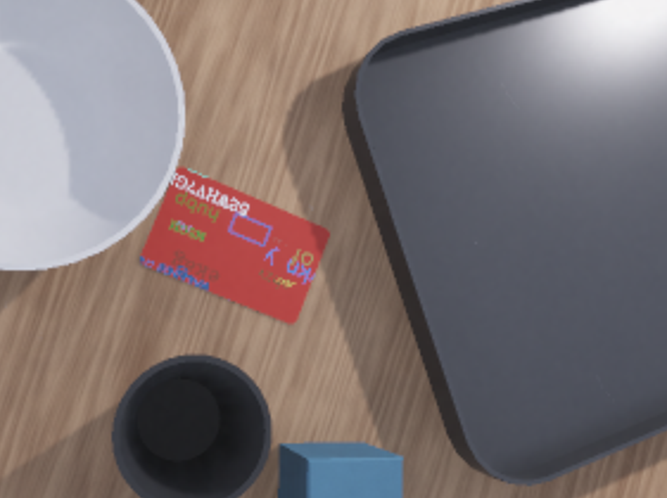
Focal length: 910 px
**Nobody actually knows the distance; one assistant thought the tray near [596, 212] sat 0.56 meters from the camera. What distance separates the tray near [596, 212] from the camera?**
0.518 meters.

